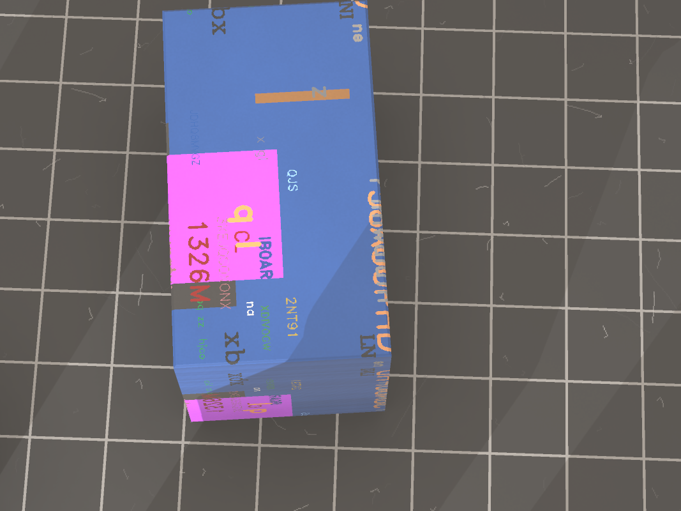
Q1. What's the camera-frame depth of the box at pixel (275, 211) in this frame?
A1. 54.6 centimetres

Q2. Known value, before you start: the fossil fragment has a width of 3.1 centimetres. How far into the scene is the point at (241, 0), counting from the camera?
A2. 64.7 centimetres

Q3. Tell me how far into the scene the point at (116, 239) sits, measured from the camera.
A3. 62 centimetres

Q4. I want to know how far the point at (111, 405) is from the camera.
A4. 60.3 centimetres

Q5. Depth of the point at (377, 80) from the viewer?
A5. 63.8 centimetres

